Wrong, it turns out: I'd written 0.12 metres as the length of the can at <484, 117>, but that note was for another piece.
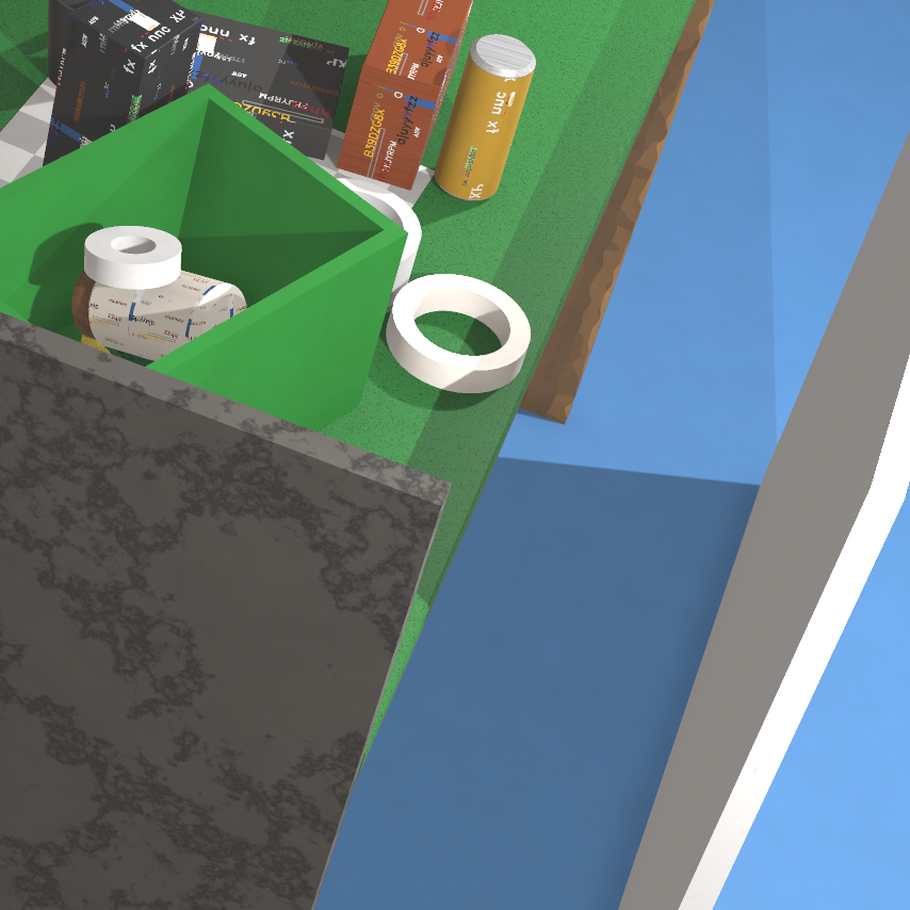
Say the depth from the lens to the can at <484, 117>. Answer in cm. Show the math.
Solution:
Physical span ≈ 13.9 cm
Edge pixels: (459, 198), (509, 36)
Apparent span = √((509 − 459)² + (198 − 36)²) = 170 px
Focal length ≈ 3140 px
Distance from the camera = focal length × physical span / apparent span = 3140 × 13.9 / 170 = 256.7 cm
